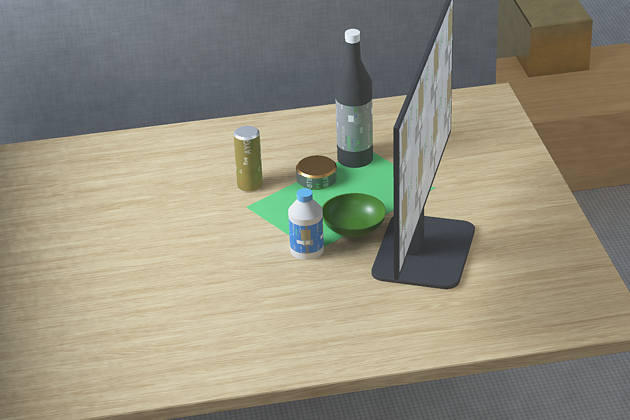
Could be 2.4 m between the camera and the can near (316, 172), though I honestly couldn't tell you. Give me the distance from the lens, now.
Along the camera's viewing axis, the can near (316, 172) is 3.24 m out.
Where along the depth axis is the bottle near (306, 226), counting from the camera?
In camera coordinates, the bottle near (306, 226) has a depth of 3.01 m.
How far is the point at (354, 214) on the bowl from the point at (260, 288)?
Going straight from the point at (354, 214) on the bowl to the point at (260, 288) covers 0.29 m.
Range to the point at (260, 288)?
In camera coordinates, the point at (260, 288) has a depth of 2.98 m.
